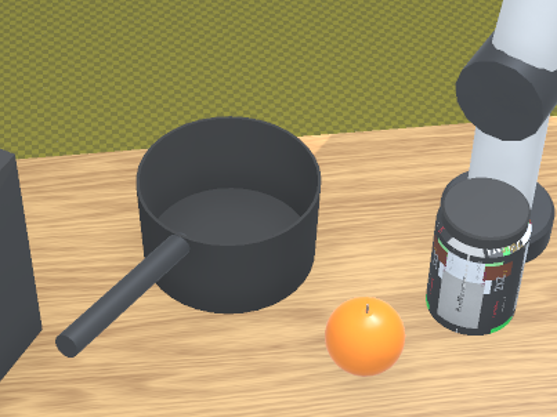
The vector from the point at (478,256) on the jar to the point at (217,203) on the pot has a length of 1ft.
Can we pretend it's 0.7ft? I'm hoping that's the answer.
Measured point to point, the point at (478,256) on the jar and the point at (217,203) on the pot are 1ft apart.
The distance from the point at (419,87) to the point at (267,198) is 4.8ft.
